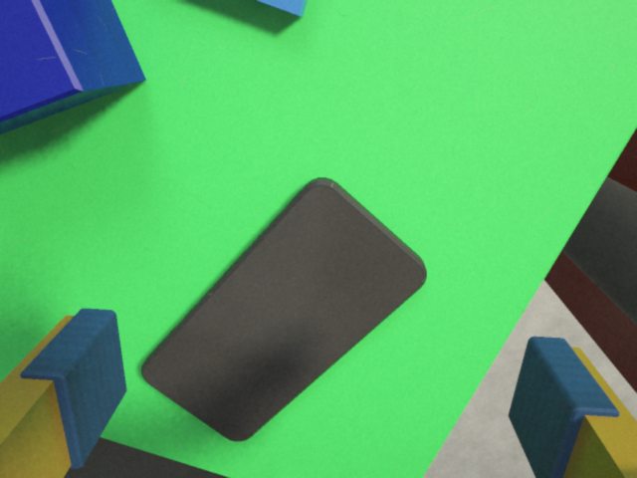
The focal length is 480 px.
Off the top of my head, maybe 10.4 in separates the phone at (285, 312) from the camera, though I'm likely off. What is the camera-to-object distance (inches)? 8.6 in
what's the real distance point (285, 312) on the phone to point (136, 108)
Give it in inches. 4.2 in
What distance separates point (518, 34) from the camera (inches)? 7 in
